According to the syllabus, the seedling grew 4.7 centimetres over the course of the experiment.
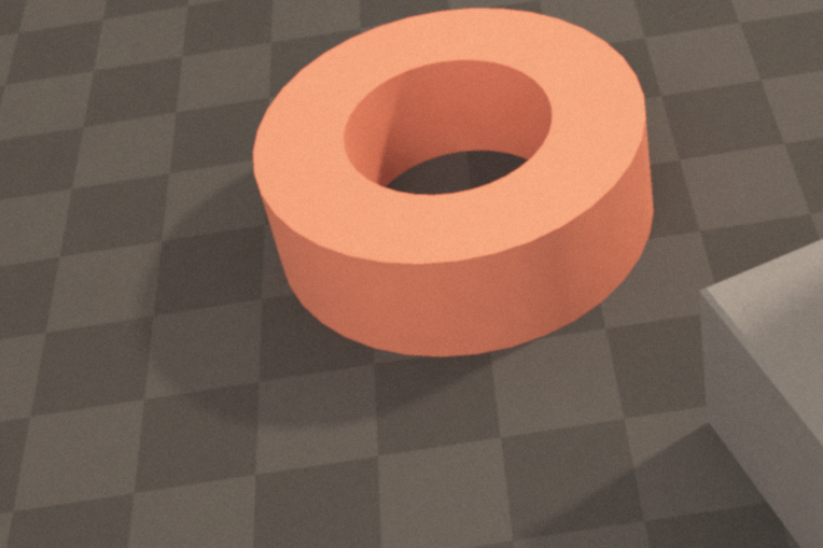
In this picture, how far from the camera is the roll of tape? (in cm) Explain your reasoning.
Physical size ≈ 5.7 cm
Edges: (263, 199), (648, 166)
Apparent size = √((648 − 263)² + (199 − 166)²) = 386 px
Focal length ≈ 1540 px
Depth = focal length × physical size ÷ apparent size = 1540 × 5.7 ÷ 386 = 22.7 cm
